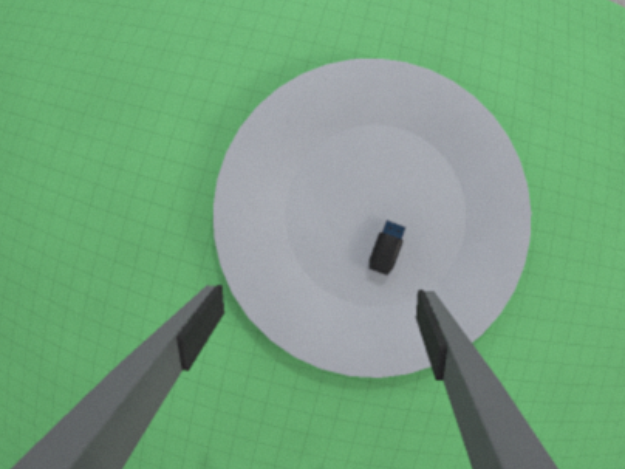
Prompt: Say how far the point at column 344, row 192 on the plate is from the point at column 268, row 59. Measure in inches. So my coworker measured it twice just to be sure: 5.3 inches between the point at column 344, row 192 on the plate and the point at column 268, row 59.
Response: Straight line: 5.3 inches.

